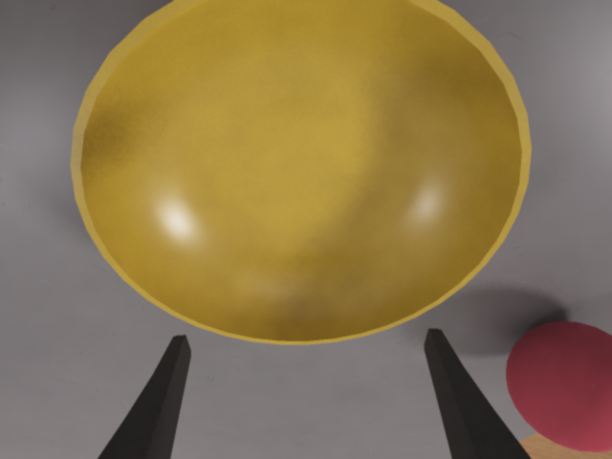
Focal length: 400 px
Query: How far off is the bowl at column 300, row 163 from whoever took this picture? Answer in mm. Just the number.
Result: 177
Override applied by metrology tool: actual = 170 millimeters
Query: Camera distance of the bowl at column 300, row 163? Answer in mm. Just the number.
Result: 170
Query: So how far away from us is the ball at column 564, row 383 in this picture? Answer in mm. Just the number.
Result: 213
